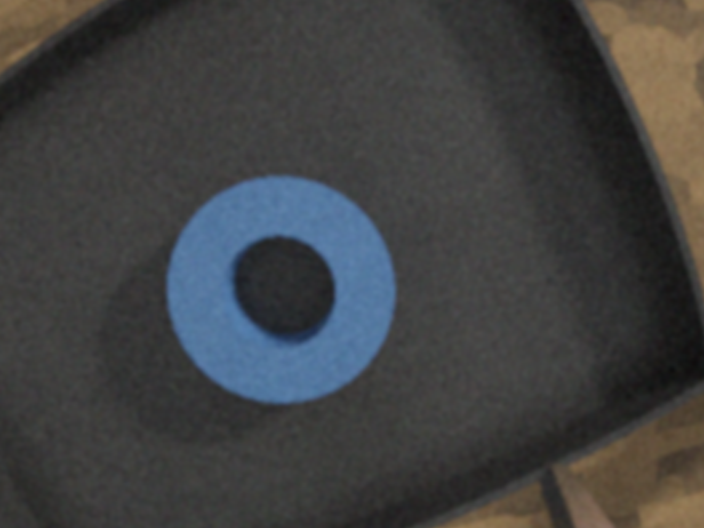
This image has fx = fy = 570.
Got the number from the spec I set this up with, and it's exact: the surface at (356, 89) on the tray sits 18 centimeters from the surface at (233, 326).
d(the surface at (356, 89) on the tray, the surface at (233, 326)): 18 centimeters
